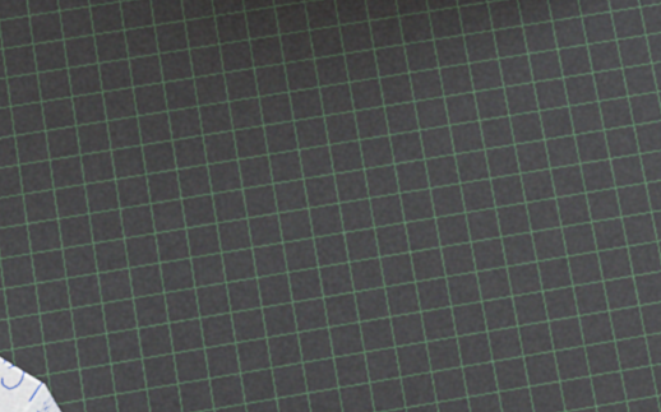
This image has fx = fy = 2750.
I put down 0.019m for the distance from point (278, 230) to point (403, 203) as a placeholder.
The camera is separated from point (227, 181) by 0.832m.
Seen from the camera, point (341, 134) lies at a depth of 0.835m.
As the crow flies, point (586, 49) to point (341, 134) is 0.08m.
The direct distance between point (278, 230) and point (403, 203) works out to 0.038m.
